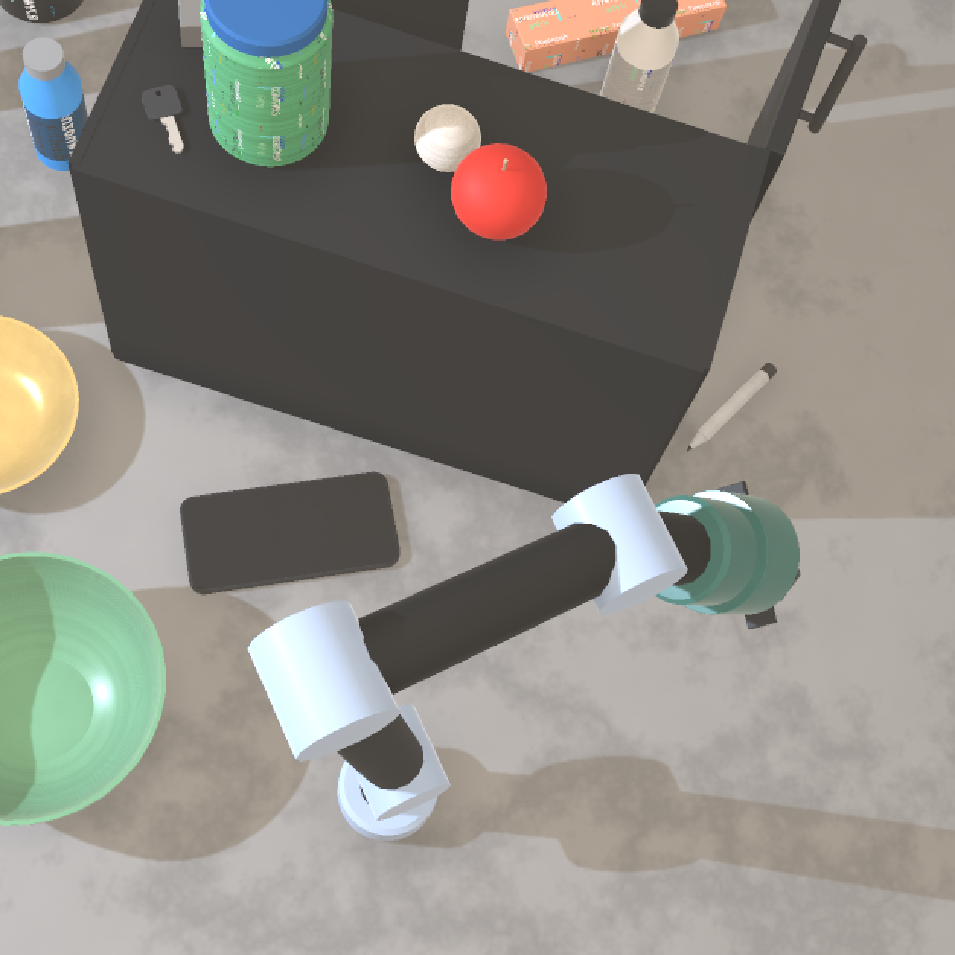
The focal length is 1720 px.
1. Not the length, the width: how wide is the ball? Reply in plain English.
roughly 4.1 cm
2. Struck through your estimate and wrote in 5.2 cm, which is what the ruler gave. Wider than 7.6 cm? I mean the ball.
no
